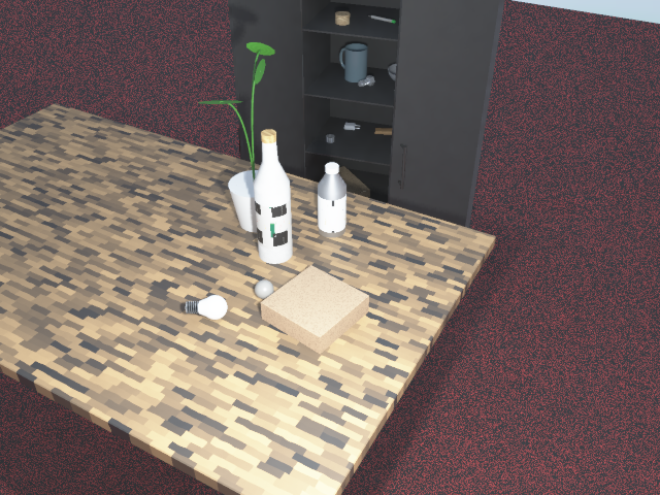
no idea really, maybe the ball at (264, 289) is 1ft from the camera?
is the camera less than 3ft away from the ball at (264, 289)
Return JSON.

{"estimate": false}

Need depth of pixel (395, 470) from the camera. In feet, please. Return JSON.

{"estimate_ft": 6}

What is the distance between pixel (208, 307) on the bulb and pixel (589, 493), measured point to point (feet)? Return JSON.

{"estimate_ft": 4}

